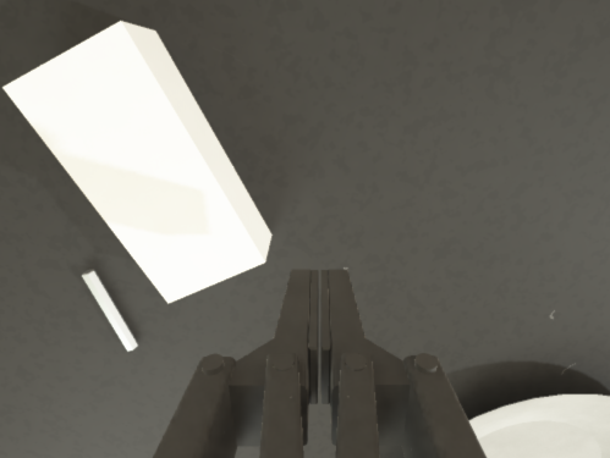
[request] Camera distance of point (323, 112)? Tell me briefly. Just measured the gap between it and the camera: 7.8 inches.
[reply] The camera is separated from point (323, 112) by 7.8 inches.
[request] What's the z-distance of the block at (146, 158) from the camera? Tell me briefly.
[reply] The camera sees the block at (146, 158) at a depth of 6.9 inches.
